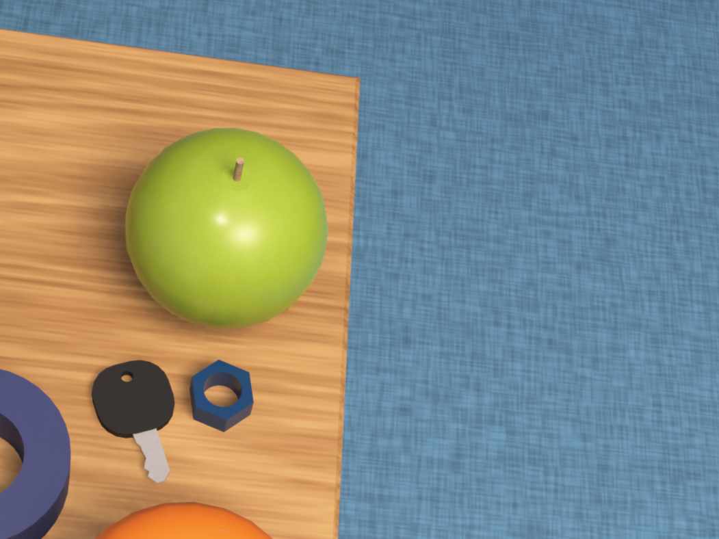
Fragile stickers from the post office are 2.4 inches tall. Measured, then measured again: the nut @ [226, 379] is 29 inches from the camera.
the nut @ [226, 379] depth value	29 inches.
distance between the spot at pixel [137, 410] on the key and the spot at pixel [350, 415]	52 inches.
